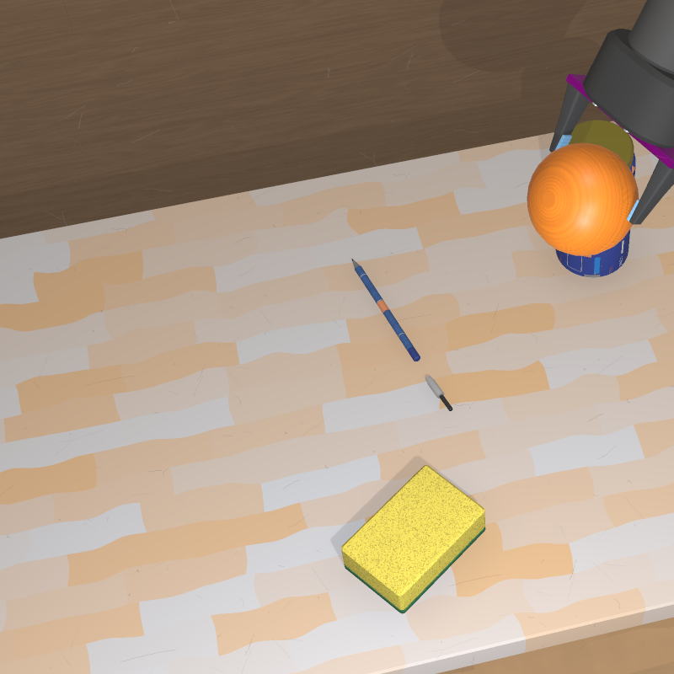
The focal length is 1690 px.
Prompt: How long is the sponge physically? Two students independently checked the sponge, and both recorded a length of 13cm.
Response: It's 13cm long.

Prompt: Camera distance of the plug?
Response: 179cm from the camera.

